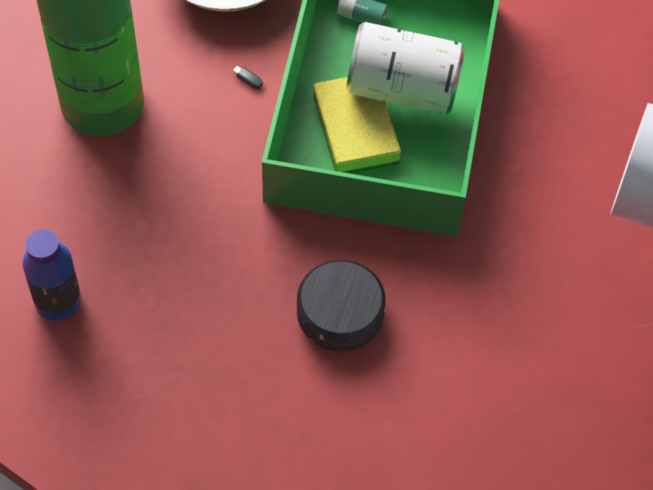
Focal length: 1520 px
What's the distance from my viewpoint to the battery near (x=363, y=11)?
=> 5.3 ft
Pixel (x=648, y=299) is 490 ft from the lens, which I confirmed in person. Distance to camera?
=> About 4.9 ft, going by the photo. Is 490 ft a typo?
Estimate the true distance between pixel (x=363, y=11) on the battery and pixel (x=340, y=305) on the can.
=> 1.2 ft
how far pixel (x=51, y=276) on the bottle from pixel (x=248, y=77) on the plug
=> 1.1 ft
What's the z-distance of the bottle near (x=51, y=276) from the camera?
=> 4.6 ft
